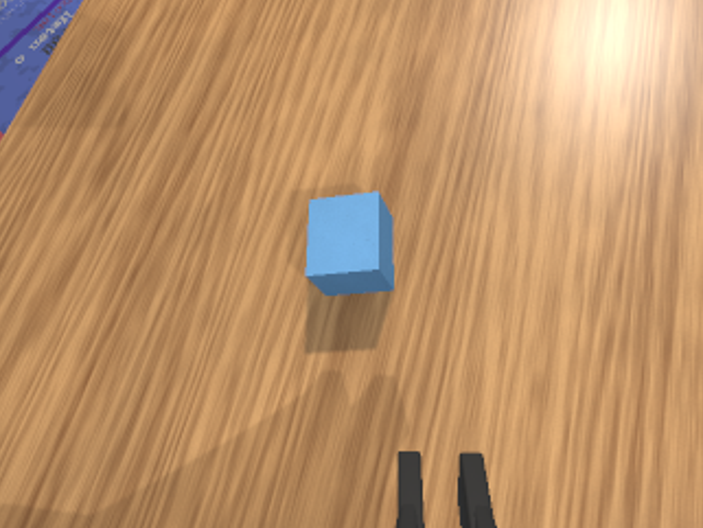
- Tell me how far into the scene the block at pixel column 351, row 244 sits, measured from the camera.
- 0.216 meters or so.
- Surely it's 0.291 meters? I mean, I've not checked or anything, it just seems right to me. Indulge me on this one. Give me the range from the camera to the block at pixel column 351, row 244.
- I'd estimate 0.216 meters.
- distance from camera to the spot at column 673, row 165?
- It's 0.216 meters away.
